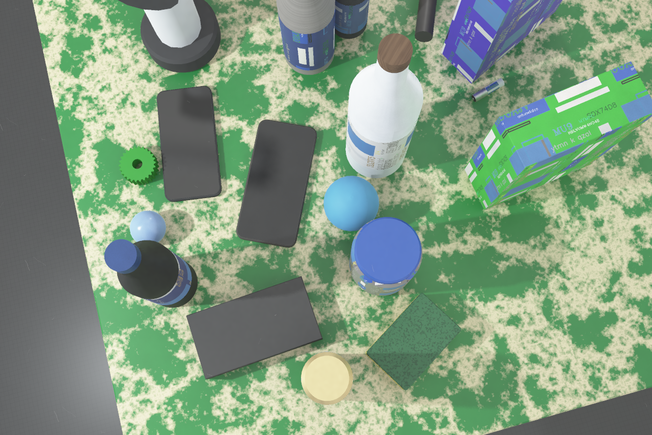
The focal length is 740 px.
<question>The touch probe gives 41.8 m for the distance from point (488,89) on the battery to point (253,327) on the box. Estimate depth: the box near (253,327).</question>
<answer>87 centimetres</answer>
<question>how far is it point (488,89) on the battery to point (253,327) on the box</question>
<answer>Roughly 41.8 centimetres. The 41.8 m figure must have the wrong number or unit.</answer>
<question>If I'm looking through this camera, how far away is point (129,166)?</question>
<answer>91.7 centimetres</answer>
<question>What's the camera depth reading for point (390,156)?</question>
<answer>83.9 centimetres</answer>
